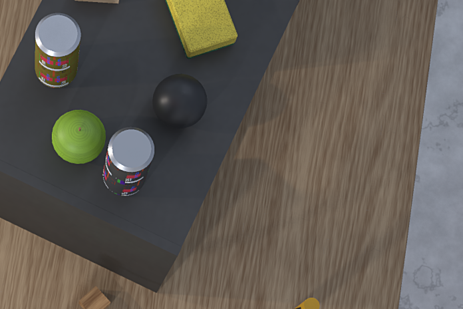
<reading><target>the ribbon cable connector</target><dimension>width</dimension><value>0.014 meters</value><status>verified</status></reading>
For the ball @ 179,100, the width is 0.07 meters.
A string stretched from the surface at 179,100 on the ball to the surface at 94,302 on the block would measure 0.4 meters.
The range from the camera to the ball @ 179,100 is 1.71 meters.
